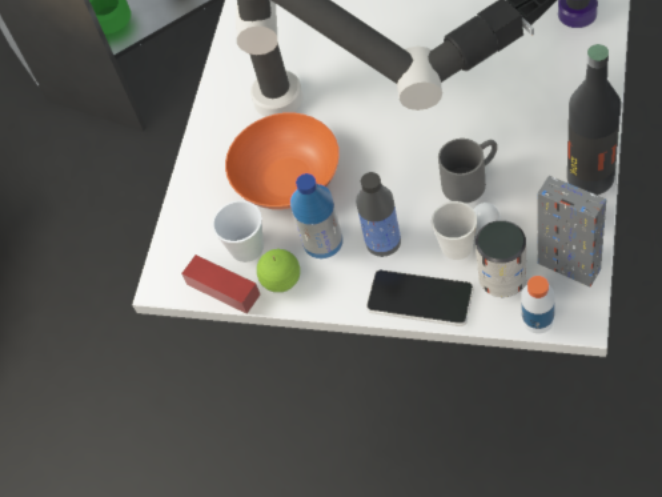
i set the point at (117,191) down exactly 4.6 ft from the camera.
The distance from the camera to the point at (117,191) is 4.6 ft.
